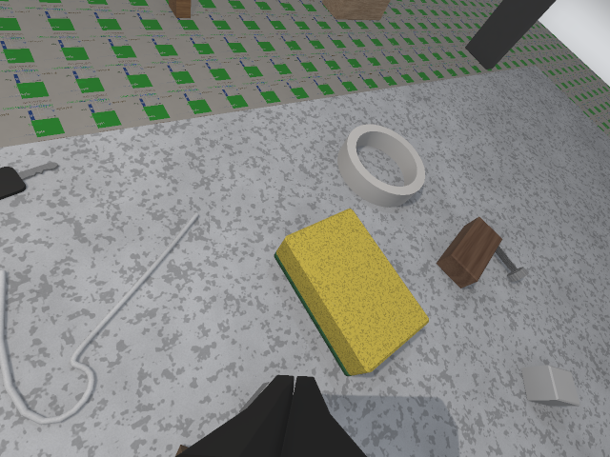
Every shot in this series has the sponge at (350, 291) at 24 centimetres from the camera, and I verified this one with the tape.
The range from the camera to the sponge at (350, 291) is 24 centimetres.
